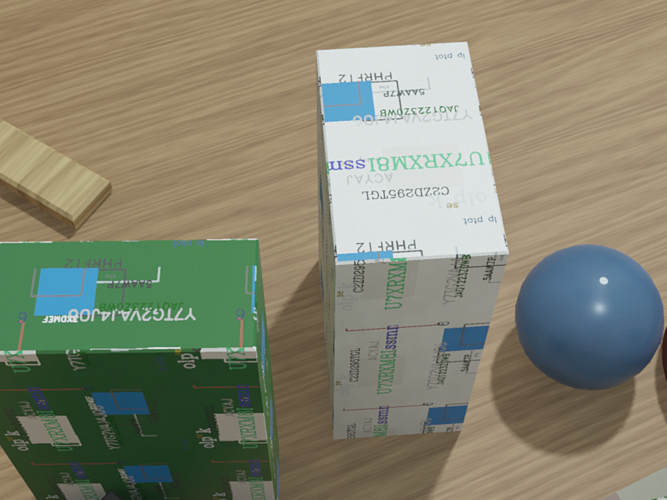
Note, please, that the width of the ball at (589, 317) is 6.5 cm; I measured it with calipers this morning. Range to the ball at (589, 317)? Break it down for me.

Real span = 6.5 cm (from the question)
Edges: (523, 281), (655, 352)
Span in pixels = √((655 − 523)² + (352 − 281)²) = 150 px
Focal length ≈ 1080 px
Distance = focal length × real span / span in pixels = 1080 × 6.5 / 150 = 46.8 cm
